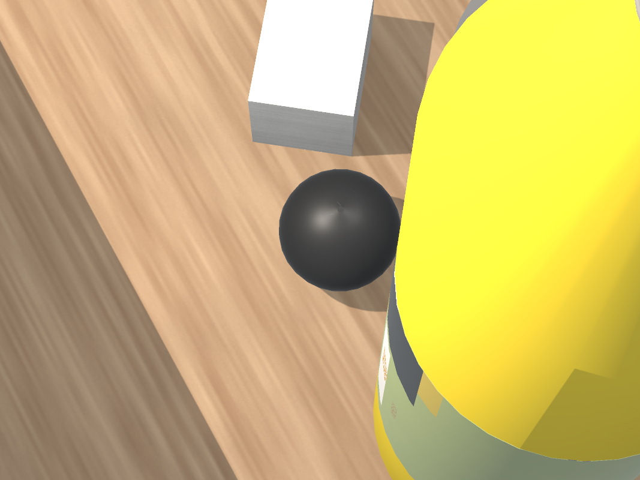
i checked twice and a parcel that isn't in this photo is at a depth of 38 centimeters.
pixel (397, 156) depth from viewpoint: 53 centimeters
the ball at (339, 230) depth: 48 centimeters
